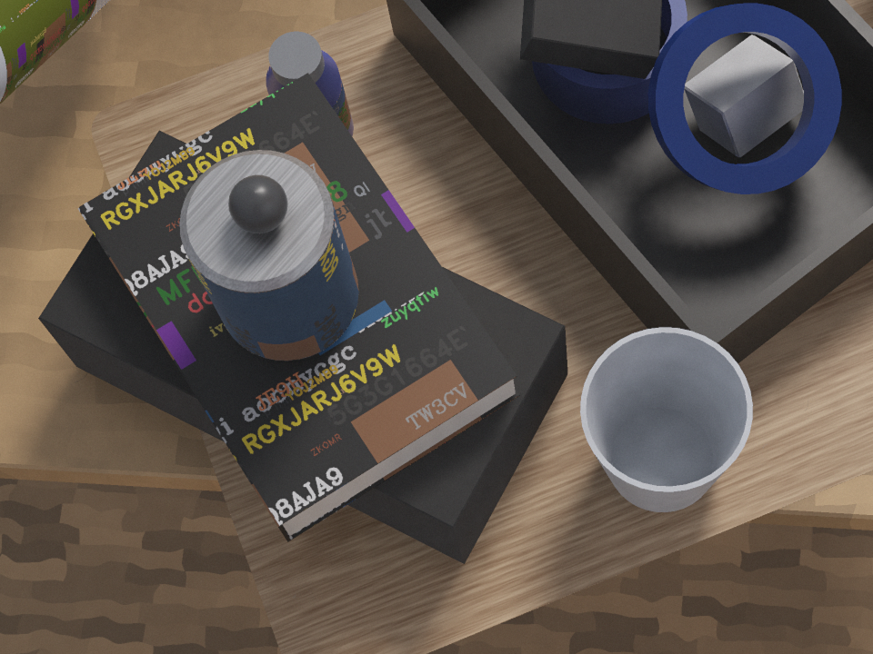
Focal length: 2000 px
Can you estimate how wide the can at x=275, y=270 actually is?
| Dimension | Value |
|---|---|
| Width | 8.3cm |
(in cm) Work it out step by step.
Real size ≈ 8.3 cm (your figure)
So the width is 8.3 cm.
